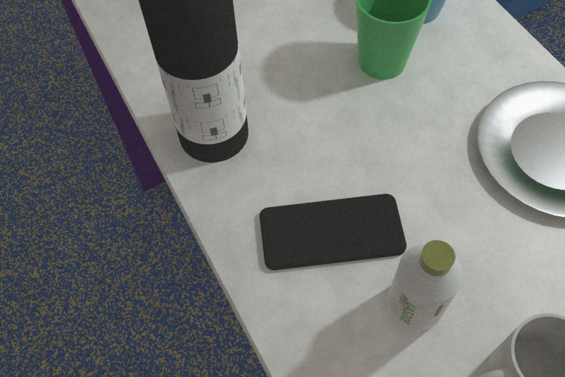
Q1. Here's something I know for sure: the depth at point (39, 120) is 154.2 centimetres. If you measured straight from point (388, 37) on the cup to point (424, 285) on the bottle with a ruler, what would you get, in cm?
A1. 28.4

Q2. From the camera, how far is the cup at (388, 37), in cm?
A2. 65.2

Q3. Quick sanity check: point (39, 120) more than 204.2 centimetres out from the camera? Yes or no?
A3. No.

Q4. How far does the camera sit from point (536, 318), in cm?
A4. 50.4

